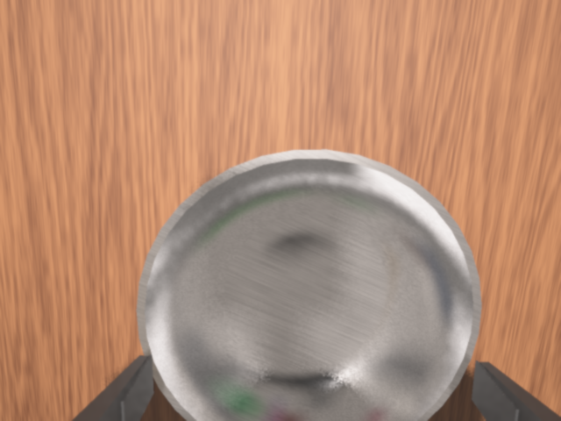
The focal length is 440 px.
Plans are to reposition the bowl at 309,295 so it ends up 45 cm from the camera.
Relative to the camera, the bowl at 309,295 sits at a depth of 18.5 cm.
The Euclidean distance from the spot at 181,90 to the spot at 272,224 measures 6.3 cm.
